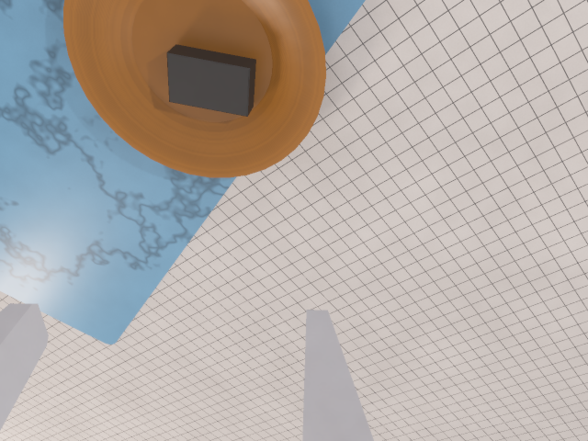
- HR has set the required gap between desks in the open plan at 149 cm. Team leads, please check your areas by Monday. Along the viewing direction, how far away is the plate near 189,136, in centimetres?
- 31.9 cm.
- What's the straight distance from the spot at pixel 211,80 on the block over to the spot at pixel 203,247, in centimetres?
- 14.4 cm.
